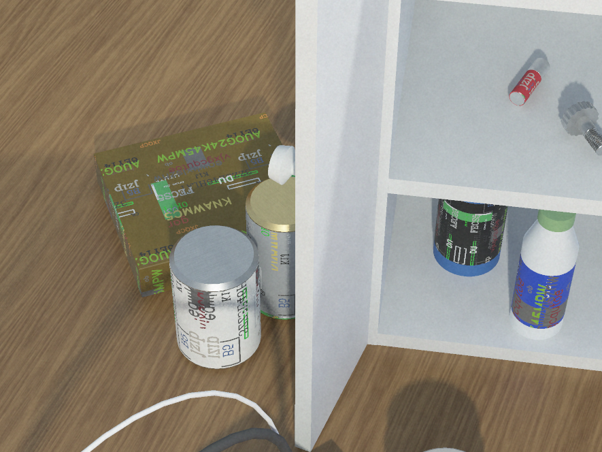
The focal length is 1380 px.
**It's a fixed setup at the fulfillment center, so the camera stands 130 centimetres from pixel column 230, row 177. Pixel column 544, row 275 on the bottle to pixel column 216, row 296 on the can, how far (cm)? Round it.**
About 27 centimetres.

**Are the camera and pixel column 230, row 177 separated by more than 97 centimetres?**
Yes.

